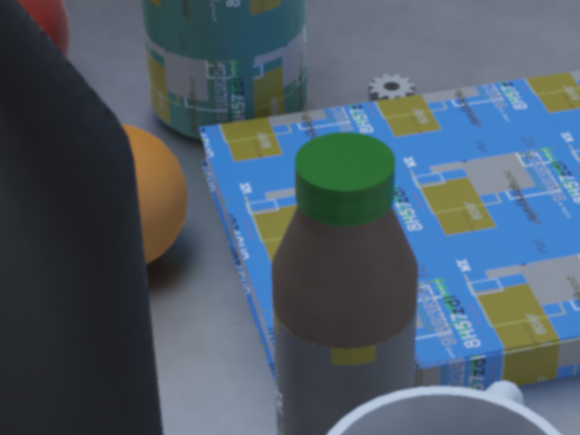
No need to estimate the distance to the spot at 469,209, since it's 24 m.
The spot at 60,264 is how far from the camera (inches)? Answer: 9.9 inches.
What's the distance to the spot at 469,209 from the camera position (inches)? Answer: I think there's been a mix-up: it looks like 24.1 inches, not 24 m.
